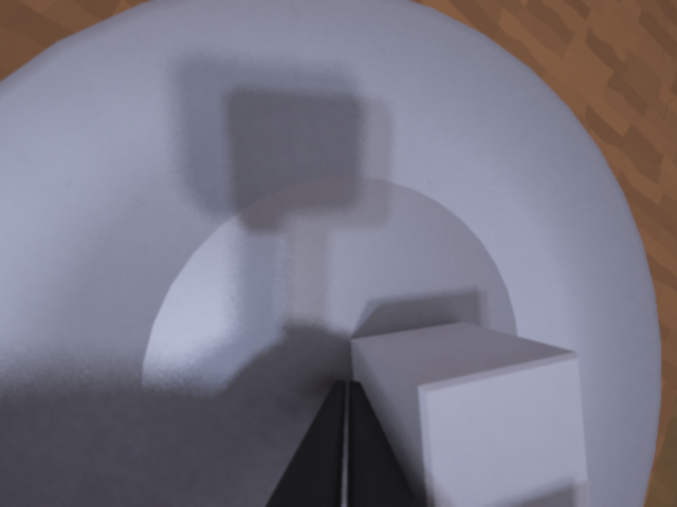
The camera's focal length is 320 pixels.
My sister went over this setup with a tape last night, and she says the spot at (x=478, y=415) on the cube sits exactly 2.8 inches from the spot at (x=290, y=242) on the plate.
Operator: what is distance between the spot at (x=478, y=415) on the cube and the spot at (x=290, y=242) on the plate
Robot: 2.8 inches.
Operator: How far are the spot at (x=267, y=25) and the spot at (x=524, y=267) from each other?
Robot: 4.9 inches.
